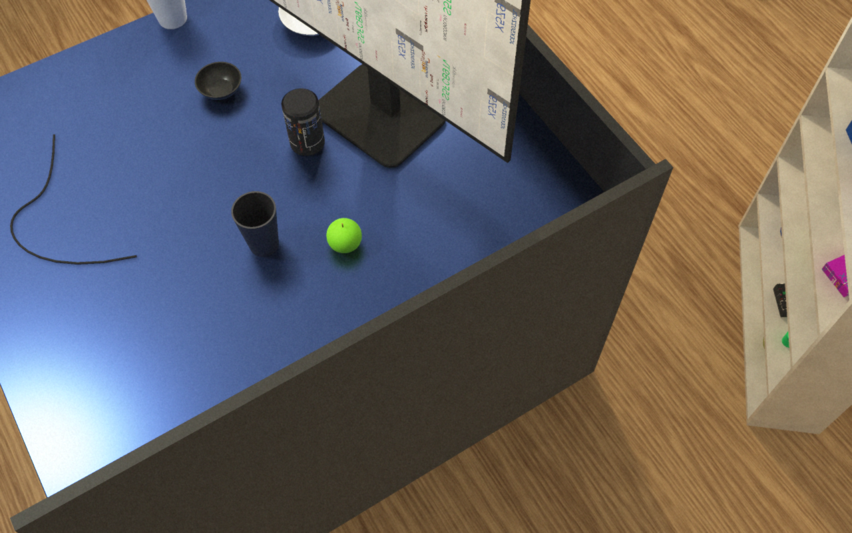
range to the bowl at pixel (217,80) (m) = 1.81
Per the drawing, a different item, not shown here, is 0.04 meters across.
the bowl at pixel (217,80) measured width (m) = 0.08
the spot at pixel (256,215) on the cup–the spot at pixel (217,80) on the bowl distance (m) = 0.37
